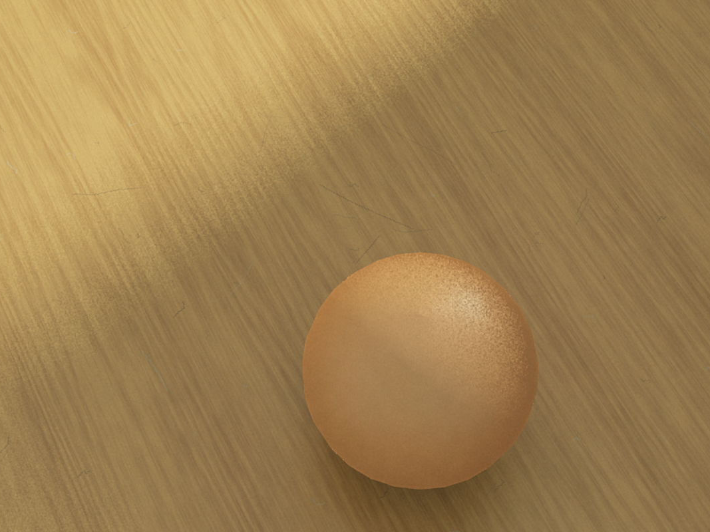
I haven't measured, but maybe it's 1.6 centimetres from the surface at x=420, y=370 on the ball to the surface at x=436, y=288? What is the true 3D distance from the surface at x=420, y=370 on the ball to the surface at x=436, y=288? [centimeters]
It comes to 2 centimetres.
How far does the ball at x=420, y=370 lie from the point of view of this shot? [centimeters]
Close to 30.6 centimetres.
